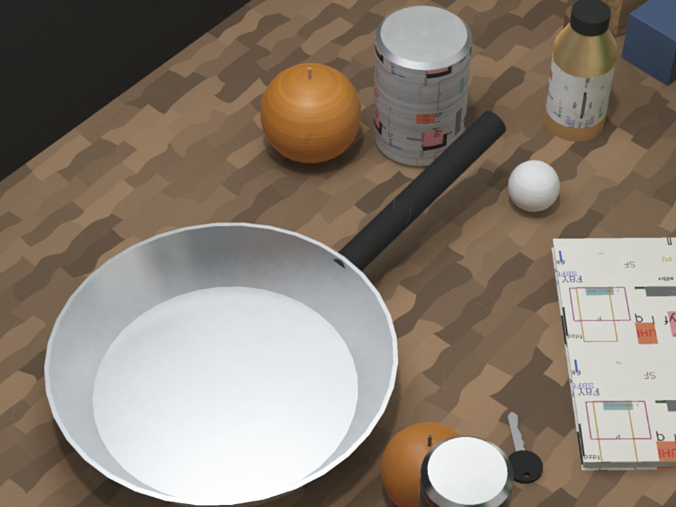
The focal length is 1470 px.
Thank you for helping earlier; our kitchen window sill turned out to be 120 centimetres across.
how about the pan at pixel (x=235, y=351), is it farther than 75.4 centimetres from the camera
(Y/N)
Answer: Y
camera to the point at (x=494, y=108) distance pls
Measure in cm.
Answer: 122.6
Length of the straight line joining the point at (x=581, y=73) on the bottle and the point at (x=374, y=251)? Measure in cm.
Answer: 22.7
